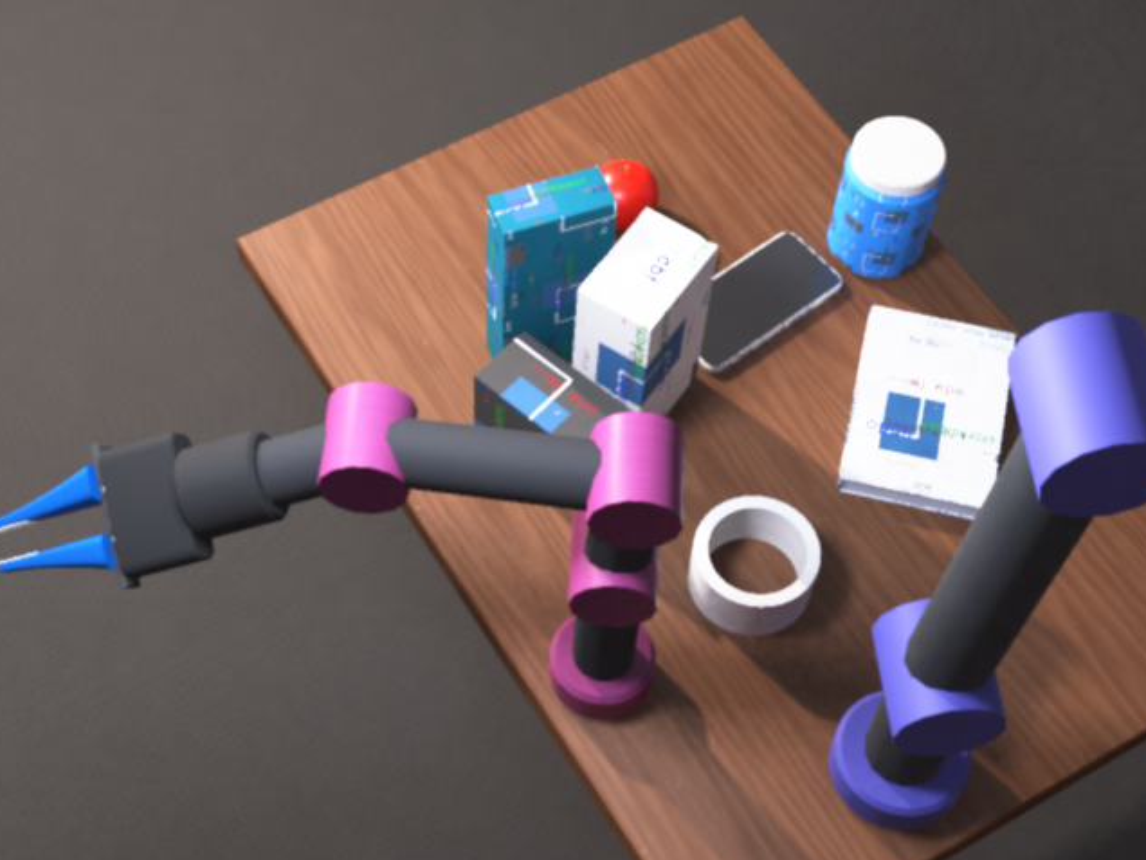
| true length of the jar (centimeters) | 14 |
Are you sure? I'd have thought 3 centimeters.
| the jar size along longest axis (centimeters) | 14 |
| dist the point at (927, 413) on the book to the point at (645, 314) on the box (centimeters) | 28 |
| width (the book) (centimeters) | 12 |
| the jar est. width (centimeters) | 8 |
